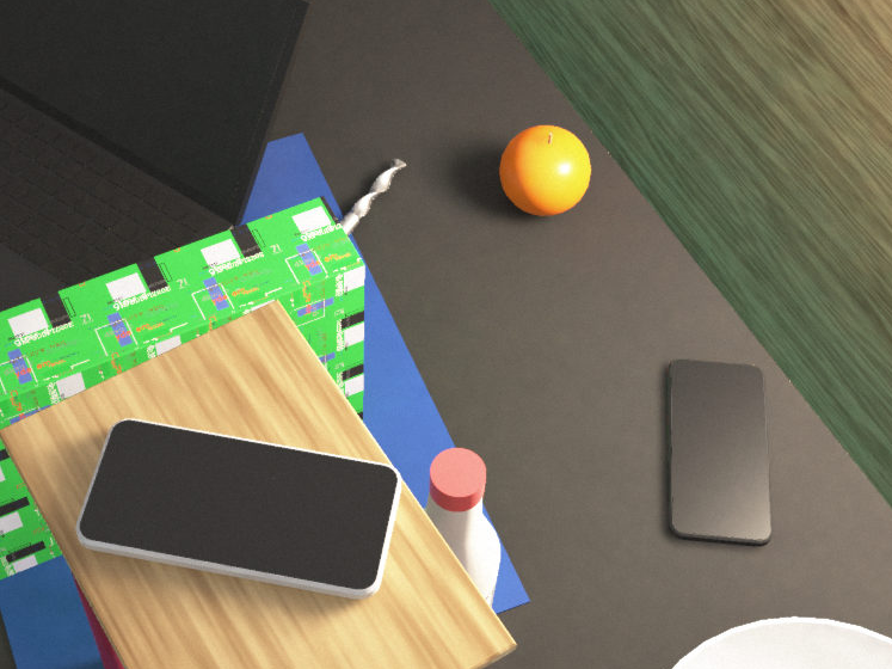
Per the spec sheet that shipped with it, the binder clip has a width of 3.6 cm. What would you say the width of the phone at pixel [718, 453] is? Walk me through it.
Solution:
Distance ≈ 109.3 cm
Opposite edges: (668, 452), (768, 452)
Size in pixels = 768 − 668 = 100 px
Focal length ≈ 1540 px
Physical size = distance × size in pixels / focal length = 109.3 × 100 / 1540 = 7.1 cm
